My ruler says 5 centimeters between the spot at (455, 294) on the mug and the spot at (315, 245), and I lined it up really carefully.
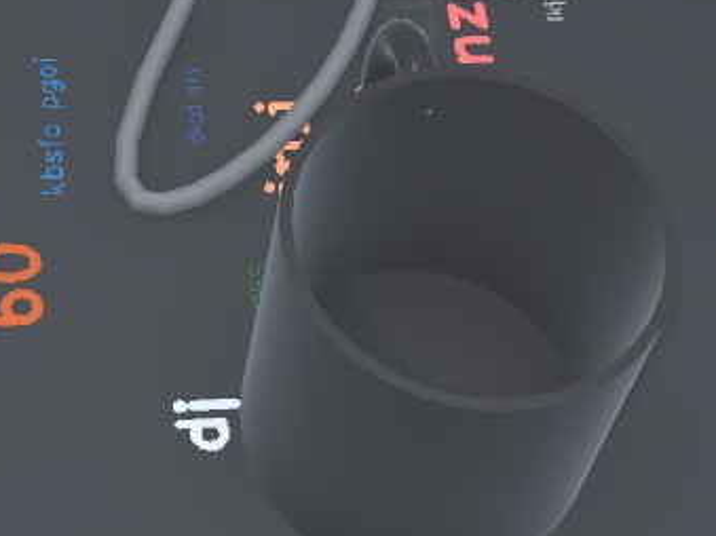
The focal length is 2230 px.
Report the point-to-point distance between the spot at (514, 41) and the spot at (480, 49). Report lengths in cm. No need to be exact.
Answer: 1 centimeter
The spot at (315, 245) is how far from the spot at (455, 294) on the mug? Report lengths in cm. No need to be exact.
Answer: 5 centimeters
